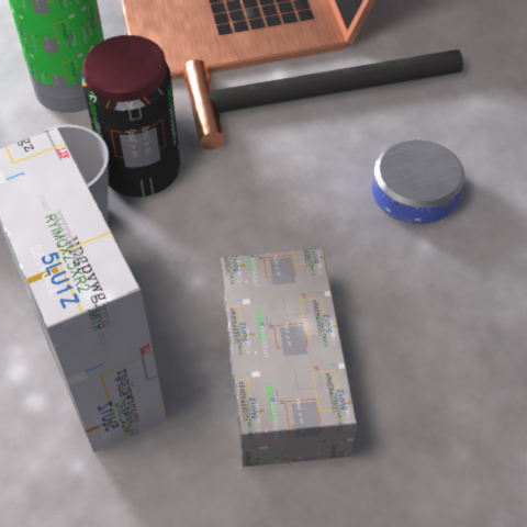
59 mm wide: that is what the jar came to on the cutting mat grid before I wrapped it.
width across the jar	59 mm
